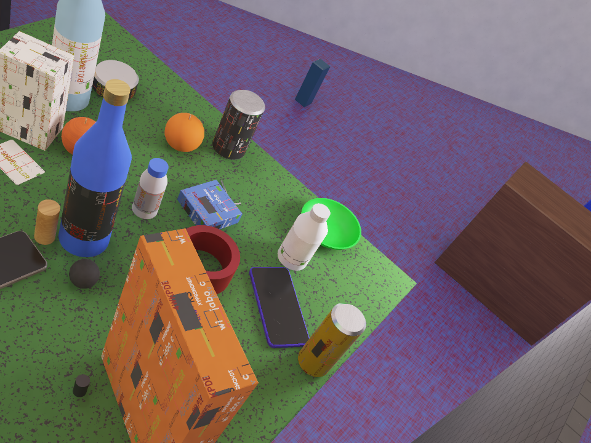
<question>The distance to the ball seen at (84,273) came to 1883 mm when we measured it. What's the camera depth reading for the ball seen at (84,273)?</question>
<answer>It's 1883 mm.</answer>
